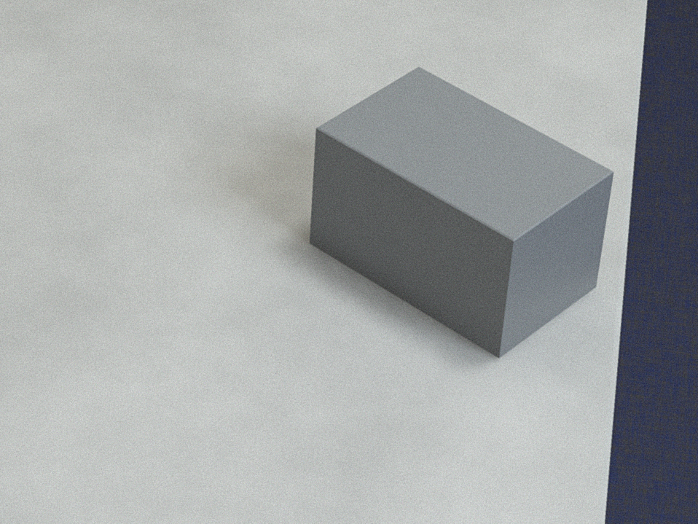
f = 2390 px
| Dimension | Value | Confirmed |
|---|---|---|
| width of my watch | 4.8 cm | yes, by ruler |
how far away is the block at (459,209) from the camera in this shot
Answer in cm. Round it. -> 76
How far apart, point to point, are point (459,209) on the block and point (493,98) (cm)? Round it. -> 15
